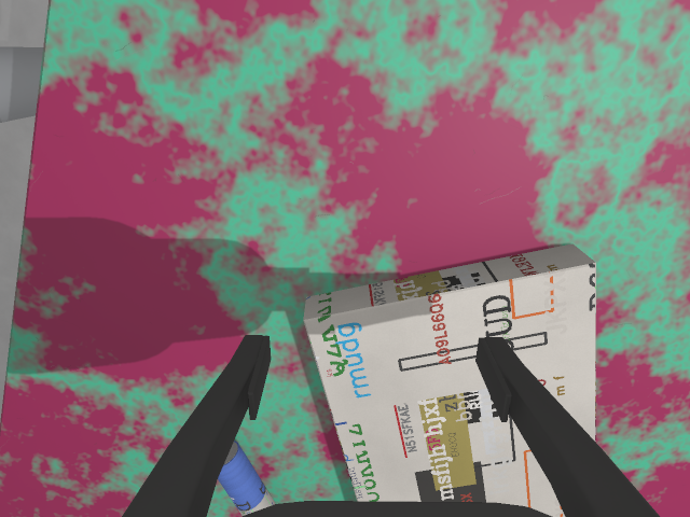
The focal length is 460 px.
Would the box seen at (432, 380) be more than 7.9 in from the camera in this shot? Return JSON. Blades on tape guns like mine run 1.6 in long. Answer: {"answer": true}
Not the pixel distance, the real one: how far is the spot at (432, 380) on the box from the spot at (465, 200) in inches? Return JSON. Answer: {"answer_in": 3.8}
